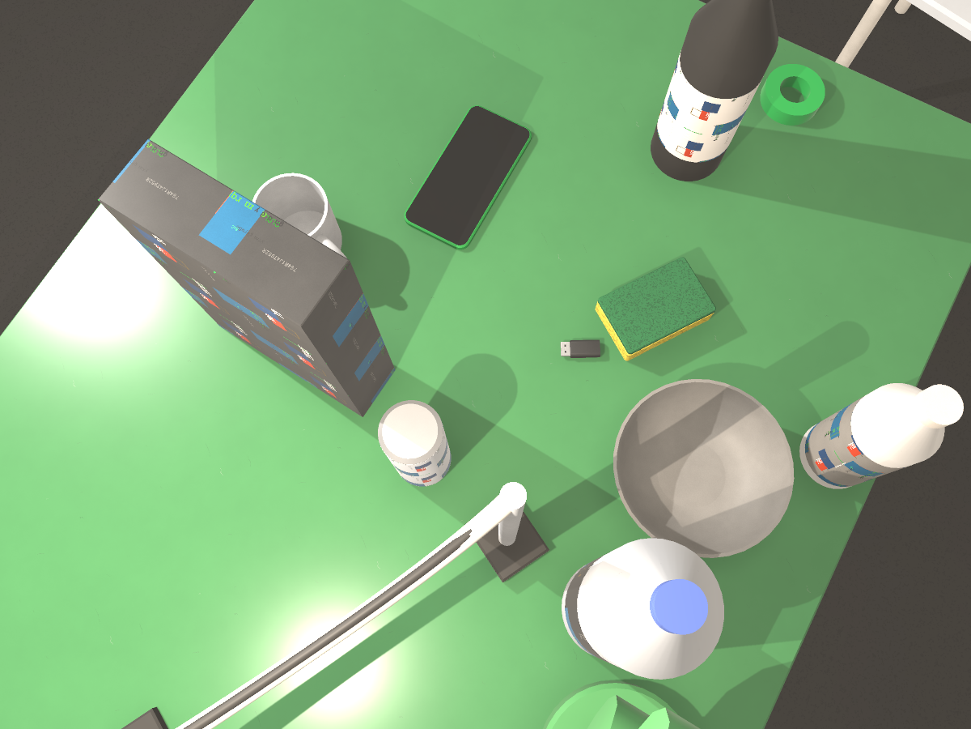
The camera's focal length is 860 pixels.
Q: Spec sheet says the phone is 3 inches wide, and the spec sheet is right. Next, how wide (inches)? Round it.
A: 3 inches
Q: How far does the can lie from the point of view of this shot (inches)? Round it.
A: 27 inches
